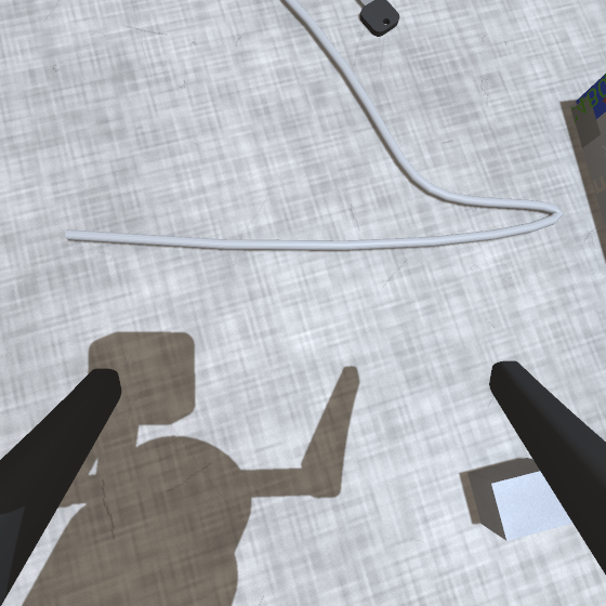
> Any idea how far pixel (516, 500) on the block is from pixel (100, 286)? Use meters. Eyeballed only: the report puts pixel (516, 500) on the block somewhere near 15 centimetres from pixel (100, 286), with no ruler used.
about 0.21 metres
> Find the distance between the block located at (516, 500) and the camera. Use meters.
about 0.188 metres
